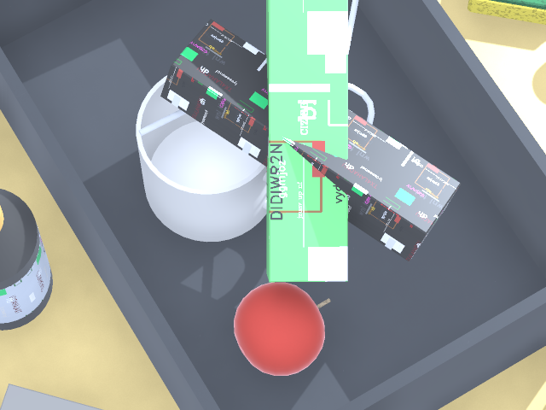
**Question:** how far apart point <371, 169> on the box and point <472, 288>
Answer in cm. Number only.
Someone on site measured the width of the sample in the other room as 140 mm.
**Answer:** 14.4

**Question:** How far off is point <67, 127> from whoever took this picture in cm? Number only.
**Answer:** 128.6

